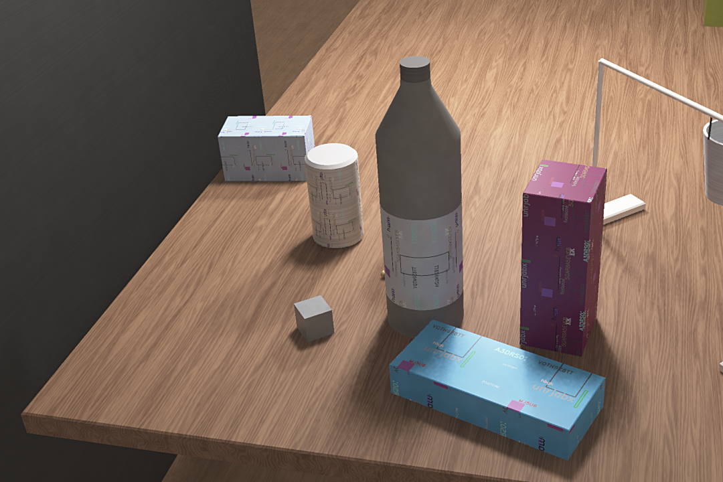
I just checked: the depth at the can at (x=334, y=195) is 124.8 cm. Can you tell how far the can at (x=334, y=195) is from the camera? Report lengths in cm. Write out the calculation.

Depth = 124.8 cm, as given
No estimate is needed, so the answer is 124.8 cm.
